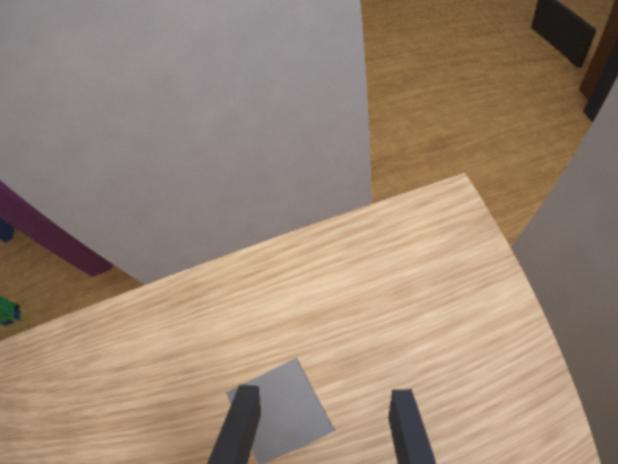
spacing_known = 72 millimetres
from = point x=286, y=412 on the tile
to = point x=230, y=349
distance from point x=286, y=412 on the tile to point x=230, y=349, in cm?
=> 7.2 cm
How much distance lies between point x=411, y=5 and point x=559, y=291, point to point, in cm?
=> 213.3 cm
